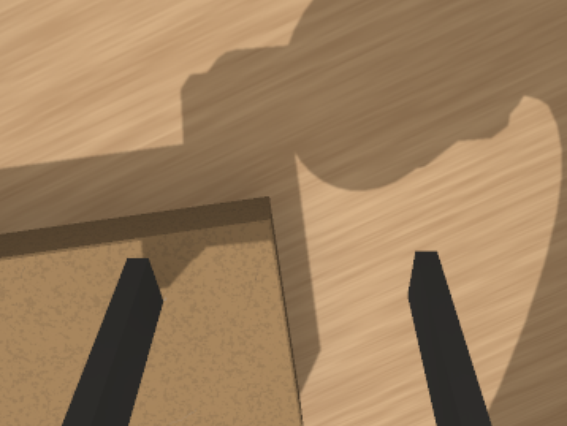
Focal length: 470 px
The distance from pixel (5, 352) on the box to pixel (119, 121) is 9.6 cm.
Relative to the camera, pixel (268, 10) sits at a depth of 18.9 cm.
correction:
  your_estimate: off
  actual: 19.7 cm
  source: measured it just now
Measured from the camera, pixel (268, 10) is 19.7 cm away.
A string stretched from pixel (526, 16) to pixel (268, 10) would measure 10.9 cm.
